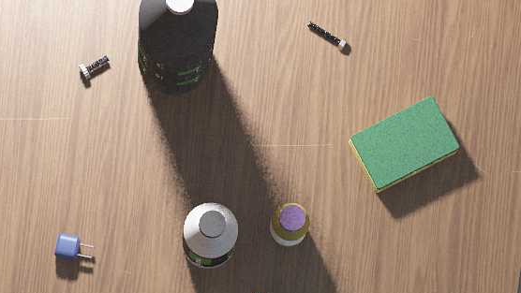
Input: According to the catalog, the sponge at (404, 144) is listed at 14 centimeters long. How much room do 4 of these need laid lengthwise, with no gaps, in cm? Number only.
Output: 56
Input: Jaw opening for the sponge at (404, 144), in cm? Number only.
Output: 9
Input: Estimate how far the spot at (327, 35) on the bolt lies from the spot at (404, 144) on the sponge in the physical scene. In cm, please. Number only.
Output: 20
